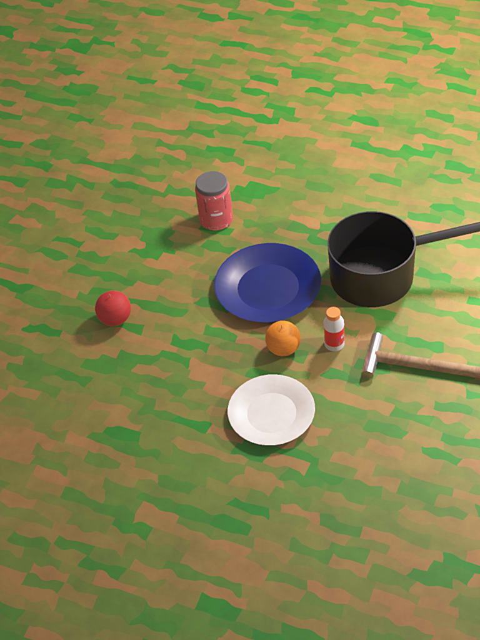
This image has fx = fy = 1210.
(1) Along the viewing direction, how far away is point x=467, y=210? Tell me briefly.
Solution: About 2.95 m.
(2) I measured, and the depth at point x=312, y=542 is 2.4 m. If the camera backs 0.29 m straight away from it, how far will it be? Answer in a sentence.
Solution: That would be 2.69 m.
